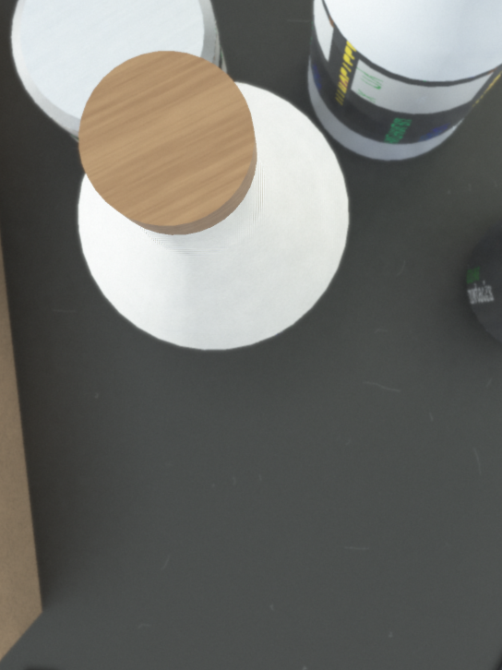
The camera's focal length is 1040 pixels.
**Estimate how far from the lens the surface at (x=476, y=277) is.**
The camera is separated from the surface at (x=476, y=277) by 44.4 cm.

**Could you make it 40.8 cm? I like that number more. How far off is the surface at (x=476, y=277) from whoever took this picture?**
The distance between the lens and the surface at (x=476, y=277) is 44.4 cm.

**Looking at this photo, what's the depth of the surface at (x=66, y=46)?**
In camera coordinates, the surface at (x=66, y=46) has a depth of 36.8 cm.

